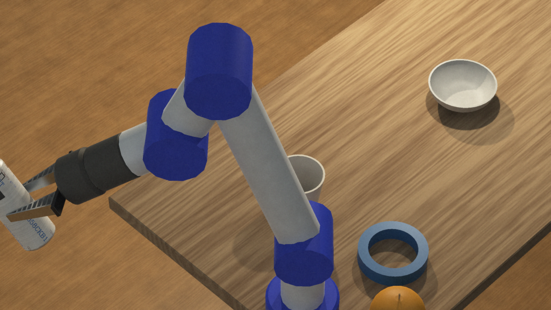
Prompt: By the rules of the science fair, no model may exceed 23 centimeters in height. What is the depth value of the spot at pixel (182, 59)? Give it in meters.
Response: Maybe 3.66 m.

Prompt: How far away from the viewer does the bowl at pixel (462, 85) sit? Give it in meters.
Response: That's 2.56 m.

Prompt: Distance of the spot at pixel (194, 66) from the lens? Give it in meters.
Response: About 1.86 m.

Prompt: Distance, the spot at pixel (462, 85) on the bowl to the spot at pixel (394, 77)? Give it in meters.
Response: Somewhere around 0.11 m.

